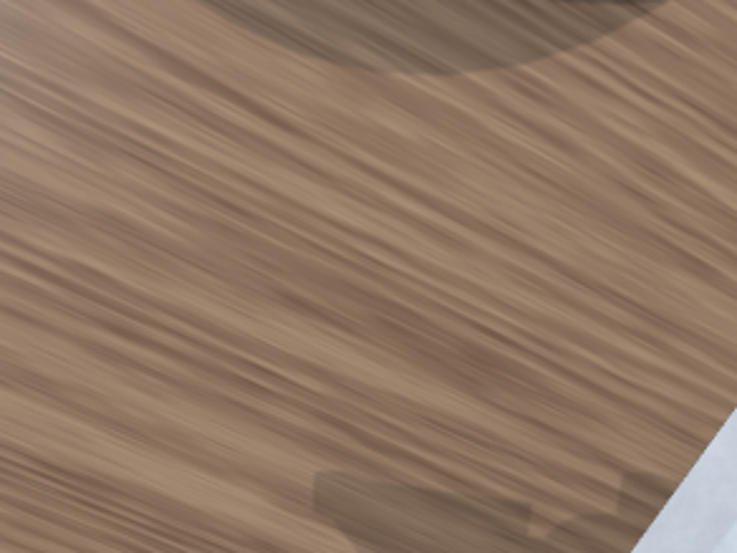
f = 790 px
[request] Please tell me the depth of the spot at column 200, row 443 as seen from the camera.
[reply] The z-distance from the camera to the spot at column 200, row 443 is 0.194 metres.
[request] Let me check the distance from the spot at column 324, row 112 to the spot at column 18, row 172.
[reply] In the real scene, the spot at column 324, row 112 and the spot at column 18, row 172 are separated by 0.07 metres, point to point.
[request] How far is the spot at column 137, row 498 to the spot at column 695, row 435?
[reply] The segment joining the spot at column 137, row 498 and the spot at column 695, row 435 has a length of 0.147 metres.
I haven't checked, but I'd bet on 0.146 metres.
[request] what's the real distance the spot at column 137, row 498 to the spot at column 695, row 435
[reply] A string stretched from the spot at column 137, row 498 to the spot at column 695, row 435 would measure 0.147 metres.
